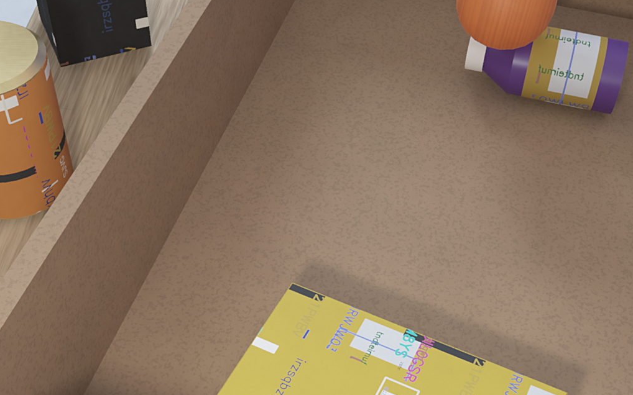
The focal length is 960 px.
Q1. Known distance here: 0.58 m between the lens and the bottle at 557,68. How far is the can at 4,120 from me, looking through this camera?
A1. 0.484 m.

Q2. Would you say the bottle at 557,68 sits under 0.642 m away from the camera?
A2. Yes.

